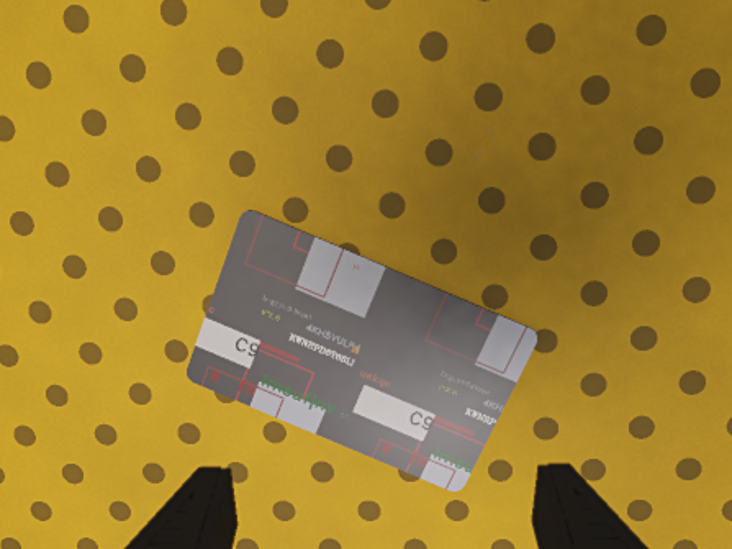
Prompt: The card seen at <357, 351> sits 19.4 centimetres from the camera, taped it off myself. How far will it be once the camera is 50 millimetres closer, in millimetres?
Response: Going by the figure you gave, it's 144 millimetres.

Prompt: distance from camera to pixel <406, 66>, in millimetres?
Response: The depth is 173 millimetres.

